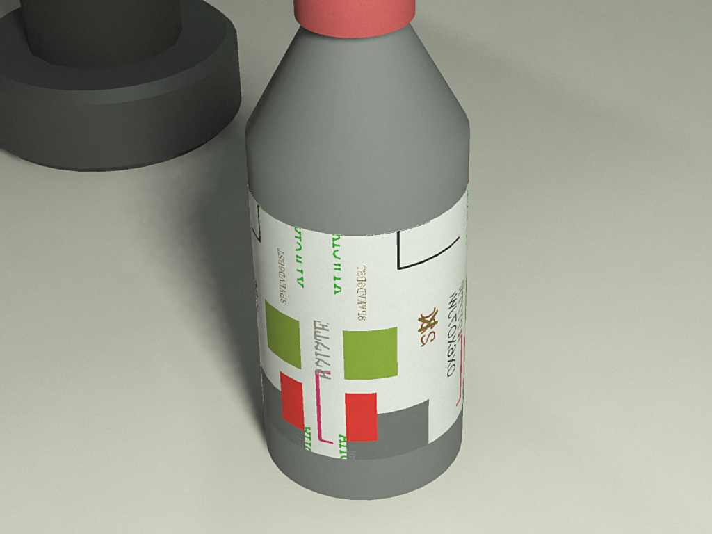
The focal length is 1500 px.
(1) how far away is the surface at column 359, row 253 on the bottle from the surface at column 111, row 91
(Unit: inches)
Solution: 8.5 inches
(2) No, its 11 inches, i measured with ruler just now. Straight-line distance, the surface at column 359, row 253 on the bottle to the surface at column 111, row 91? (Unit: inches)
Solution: 11 inches
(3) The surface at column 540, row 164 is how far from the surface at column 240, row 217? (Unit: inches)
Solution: 6.1 inches
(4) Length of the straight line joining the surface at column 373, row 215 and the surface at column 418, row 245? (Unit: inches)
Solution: 0.8 inches
